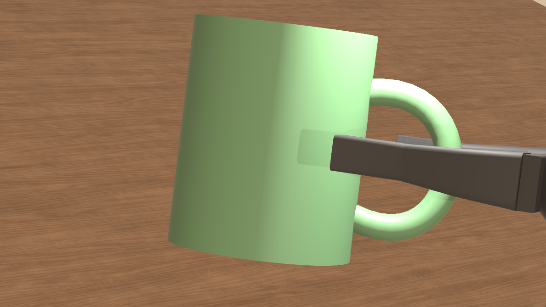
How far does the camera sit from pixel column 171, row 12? ~421 cm
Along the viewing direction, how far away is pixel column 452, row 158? ~51 cm
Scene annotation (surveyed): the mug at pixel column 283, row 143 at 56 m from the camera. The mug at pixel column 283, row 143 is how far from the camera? It looks closer to 56 cm, so I'd double-check that 56 m.
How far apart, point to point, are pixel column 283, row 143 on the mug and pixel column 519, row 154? ~10 cm
